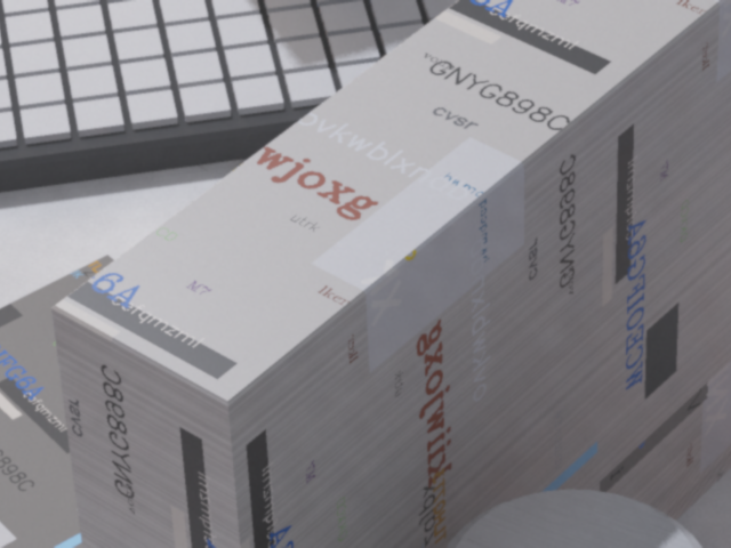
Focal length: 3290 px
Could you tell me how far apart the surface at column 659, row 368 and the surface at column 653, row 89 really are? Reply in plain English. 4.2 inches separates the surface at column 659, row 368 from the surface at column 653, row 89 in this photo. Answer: According to the information above, 4.2 inches.
